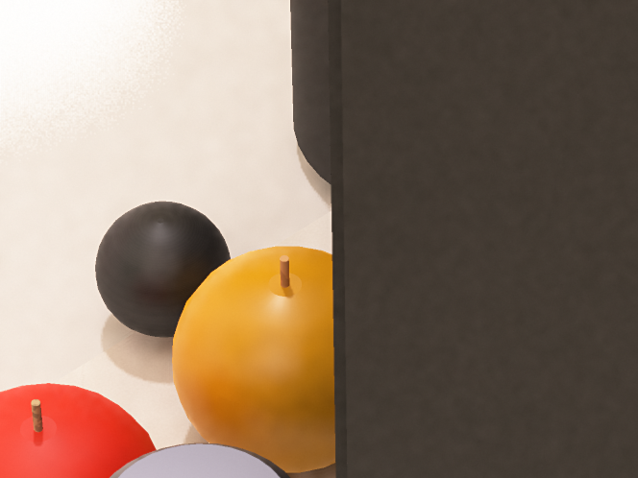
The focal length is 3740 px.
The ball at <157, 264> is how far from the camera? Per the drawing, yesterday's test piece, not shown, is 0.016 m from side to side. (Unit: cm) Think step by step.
Actual size ~ 3.1 cm
Endpoints: (109, 229), (193, 291)
Apparent size = sqrt((193 - 109)**2 + (291 - 229)**2) = 104 px
Distance from the camera = focal length * actual size / apparent size = 3740 * 3.1 / 104 = 111.5 cm
